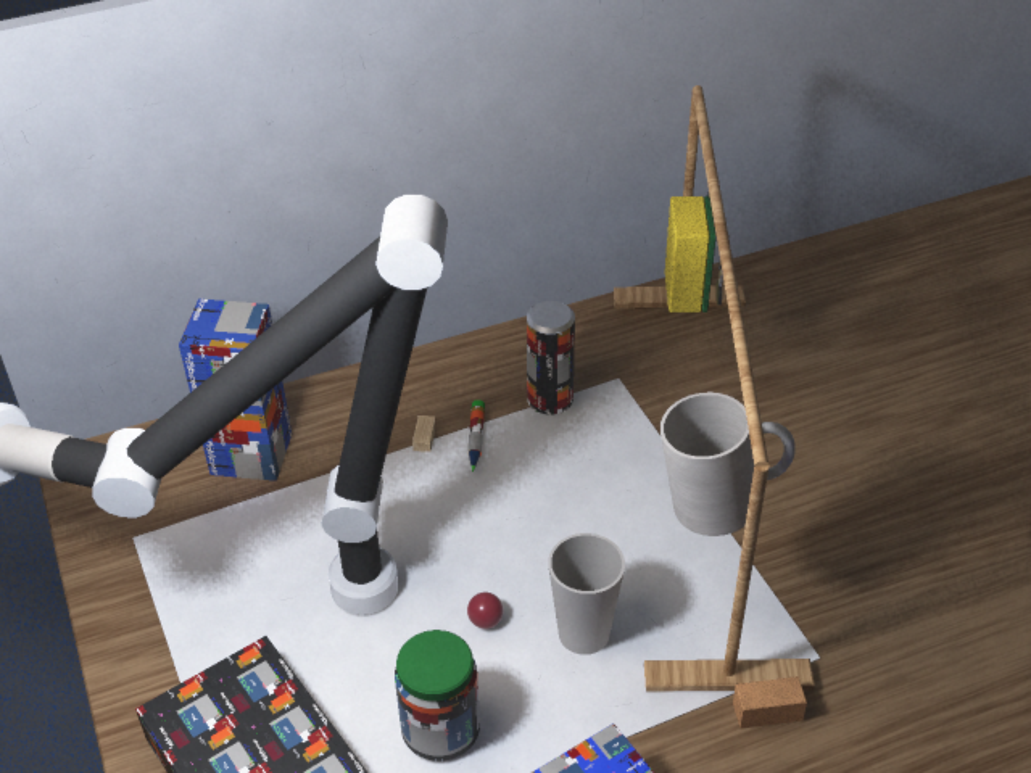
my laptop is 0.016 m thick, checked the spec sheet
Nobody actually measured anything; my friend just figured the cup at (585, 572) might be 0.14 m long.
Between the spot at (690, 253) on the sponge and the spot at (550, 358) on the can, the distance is 0.21 m.
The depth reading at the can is 1.57 m.
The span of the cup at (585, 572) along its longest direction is 0.12 m.
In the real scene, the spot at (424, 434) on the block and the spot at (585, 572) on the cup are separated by 0.29 m, point to point.
